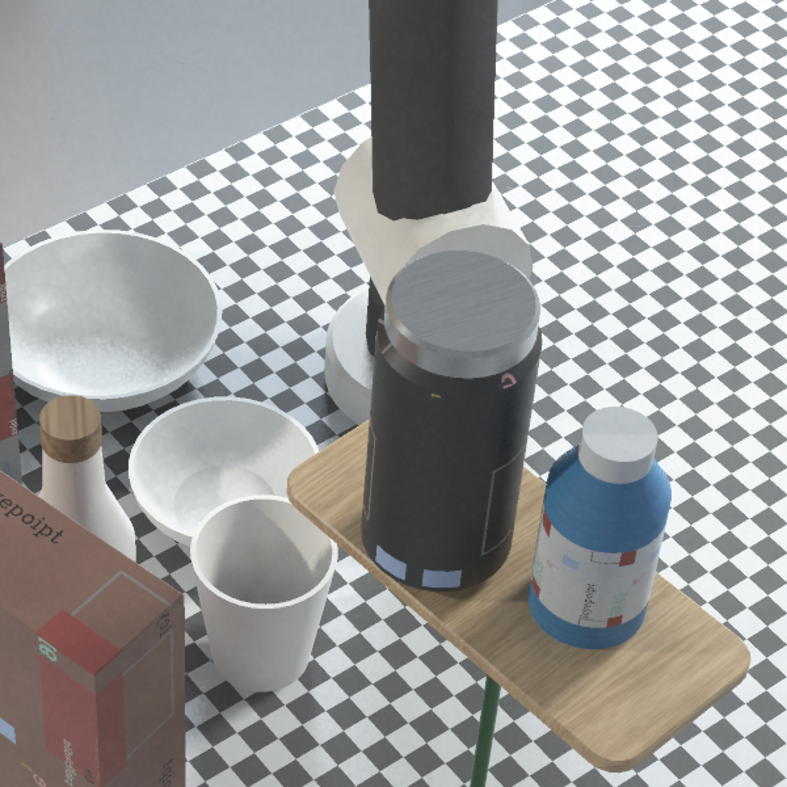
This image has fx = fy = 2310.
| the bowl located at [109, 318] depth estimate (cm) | 150.2 |
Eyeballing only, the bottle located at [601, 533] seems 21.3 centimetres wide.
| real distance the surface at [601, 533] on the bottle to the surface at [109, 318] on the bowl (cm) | 63.1 |
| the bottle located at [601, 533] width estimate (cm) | 5 |
